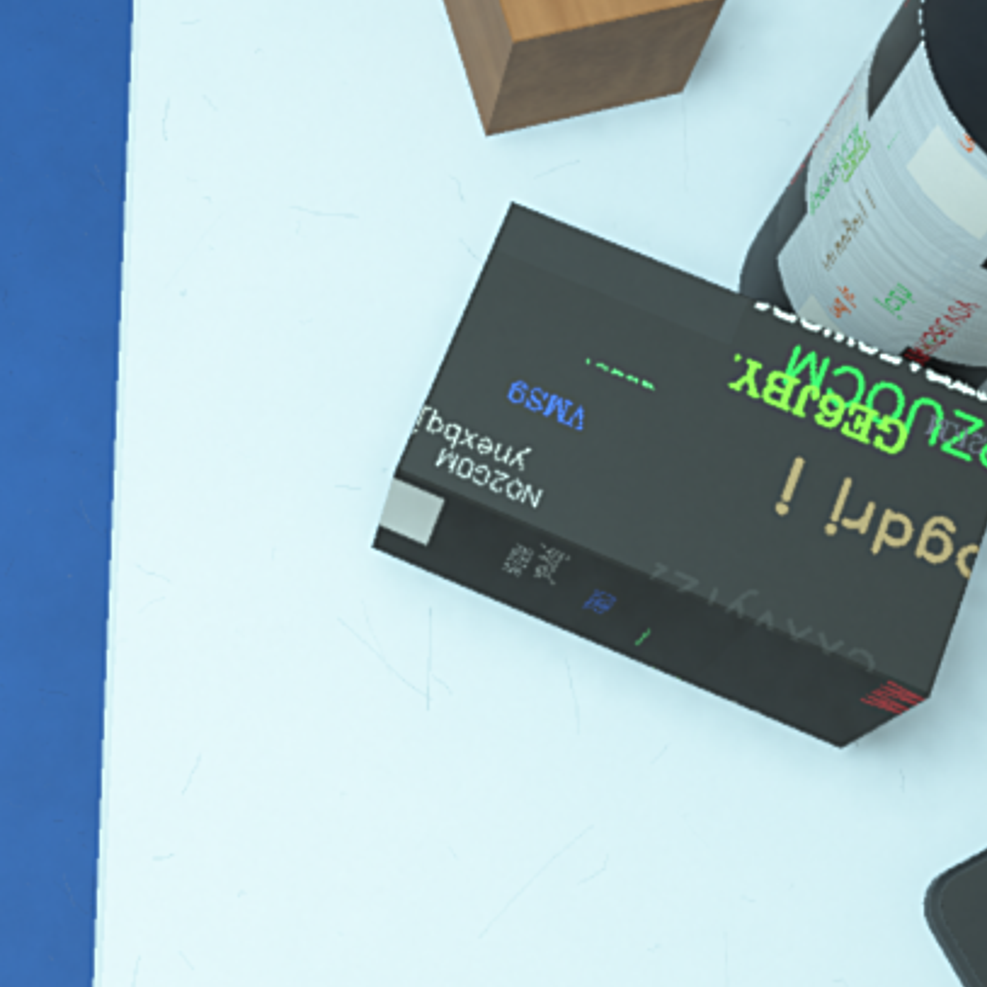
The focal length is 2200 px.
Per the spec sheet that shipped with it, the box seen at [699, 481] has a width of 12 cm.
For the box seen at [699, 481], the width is 12 cm.
